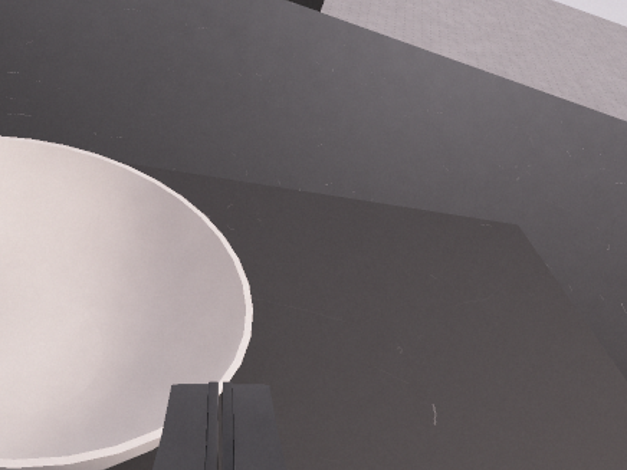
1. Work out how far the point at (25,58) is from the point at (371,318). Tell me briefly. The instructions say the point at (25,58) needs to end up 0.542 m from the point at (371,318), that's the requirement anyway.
The 3D distance between the point at (25,58) and the point at (371,318) comes to 0.319 m.
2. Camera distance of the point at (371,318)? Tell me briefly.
Relative to the camera, the point at (371,318) sits at a depth of 0.412 m.
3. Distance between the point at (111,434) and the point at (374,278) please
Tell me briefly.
Taking depth into account, the point at (111,434) and the point at (374,278) are 0.211 m apart.
